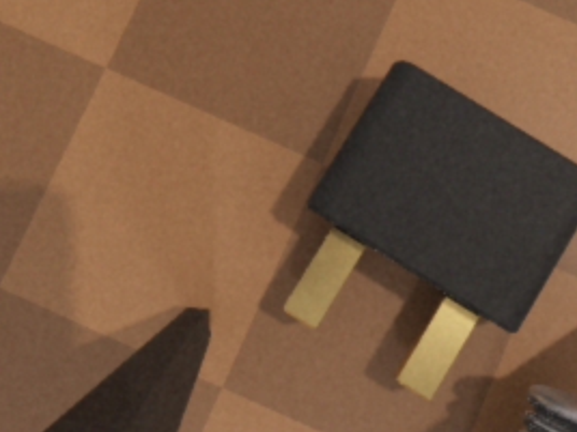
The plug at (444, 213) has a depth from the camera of 9.7 cm.
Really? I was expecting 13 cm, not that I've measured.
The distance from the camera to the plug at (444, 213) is 9.7 cm.
